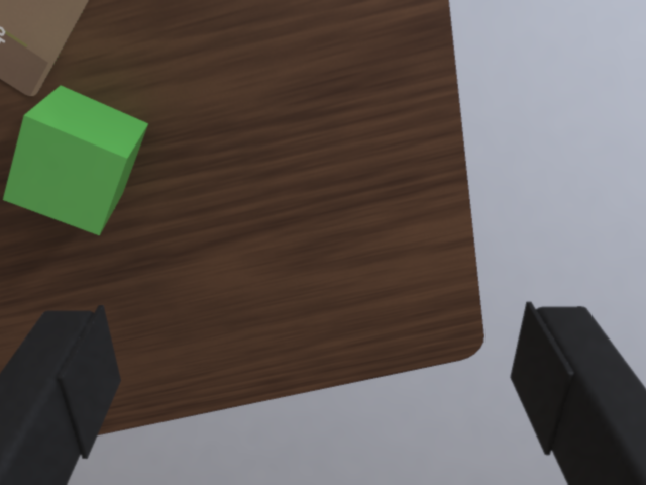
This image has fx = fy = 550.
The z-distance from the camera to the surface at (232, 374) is 268 mm.
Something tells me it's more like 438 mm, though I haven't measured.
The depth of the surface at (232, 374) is 268 mm.
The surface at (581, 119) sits 209 mm from the camera.
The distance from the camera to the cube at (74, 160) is 172 mm.
